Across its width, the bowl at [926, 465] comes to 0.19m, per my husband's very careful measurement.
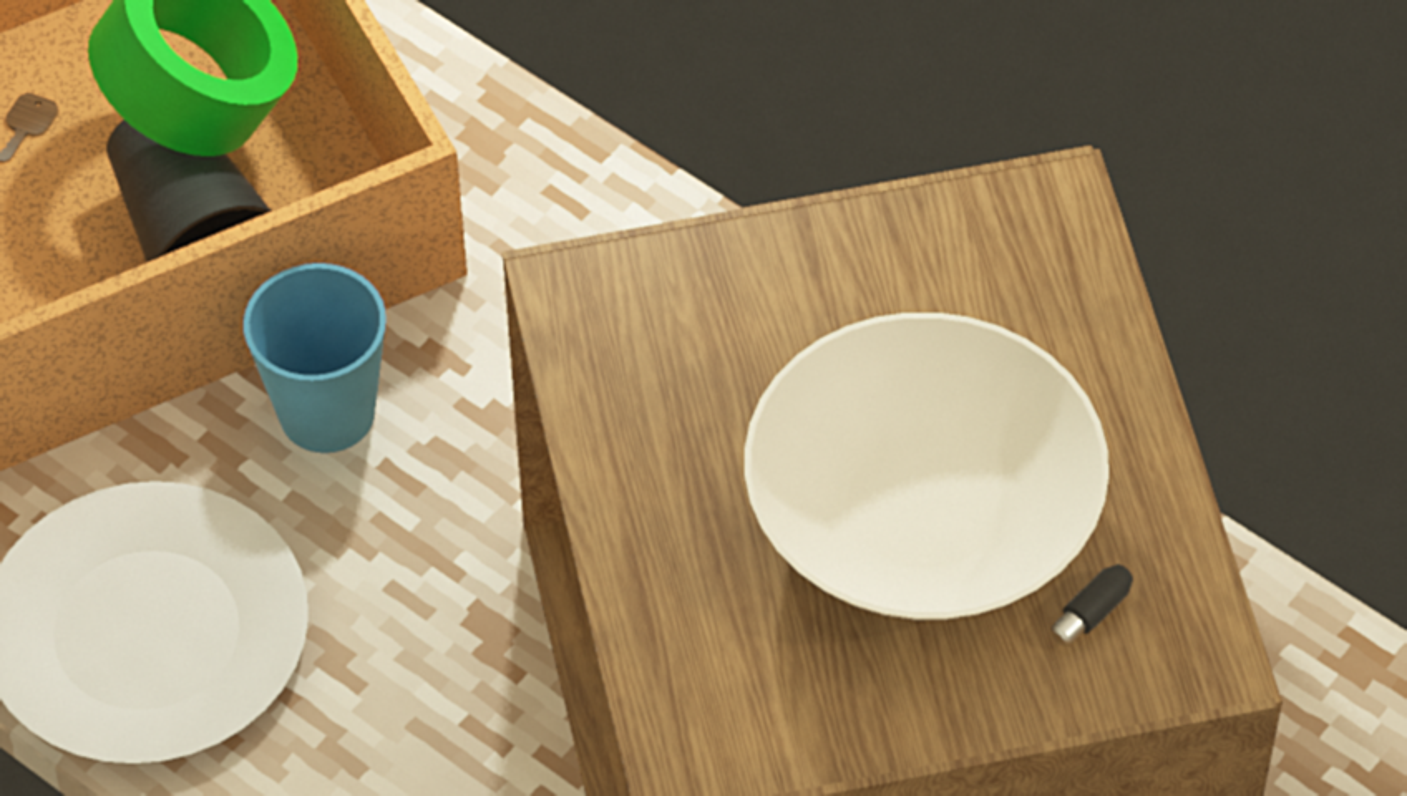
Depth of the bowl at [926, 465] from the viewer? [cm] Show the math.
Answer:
Physical span: about 19.0 cm (as stated)
Opposite edges: (745, 465), (1107, 465)
Span in pixels = 1107 - 745 = 362 px
Focal length: about 4500 px
Depth = focal length * physical span / span in pixels = 4500 * 19.0 / 362 = 236.2 cm
